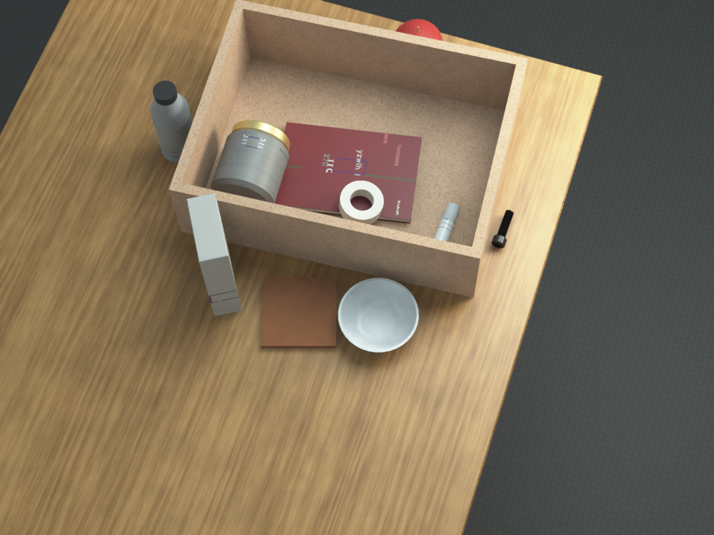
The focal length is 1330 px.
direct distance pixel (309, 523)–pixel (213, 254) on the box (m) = 0.35
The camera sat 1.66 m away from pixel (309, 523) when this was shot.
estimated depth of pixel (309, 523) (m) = 1.66
